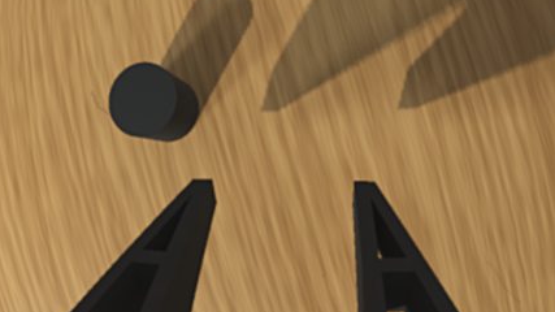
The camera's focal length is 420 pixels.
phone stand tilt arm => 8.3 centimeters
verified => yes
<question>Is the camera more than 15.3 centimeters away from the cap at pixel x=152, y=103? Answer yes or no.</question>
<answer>no</answer>
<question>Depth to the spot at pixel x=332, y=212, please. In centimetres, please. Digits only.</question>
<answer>12.1</answer>
